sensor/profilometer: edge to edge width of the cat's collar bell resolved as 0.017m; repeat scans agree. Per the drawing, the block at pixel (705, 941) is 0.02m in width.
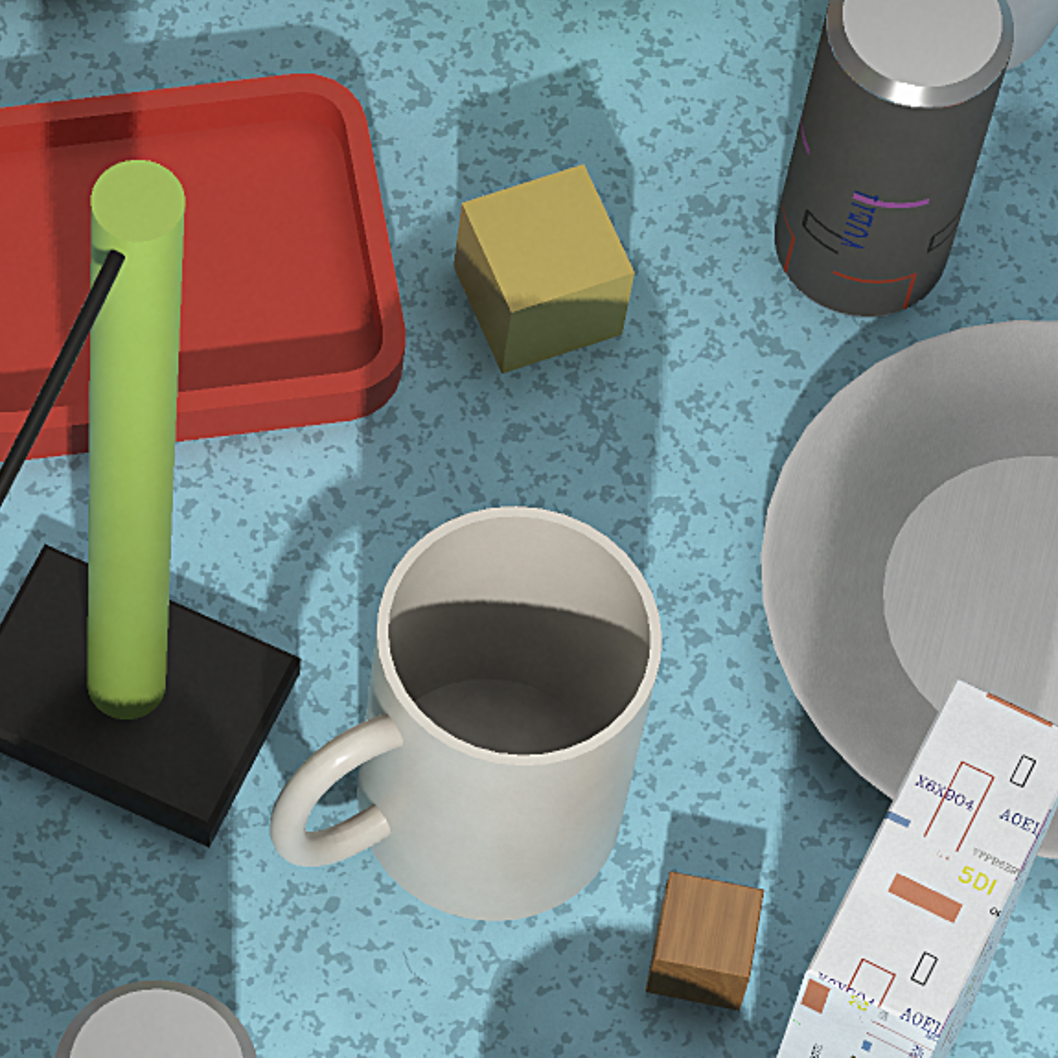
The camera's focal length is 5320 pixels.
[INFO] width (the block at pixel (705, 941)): 0.02m
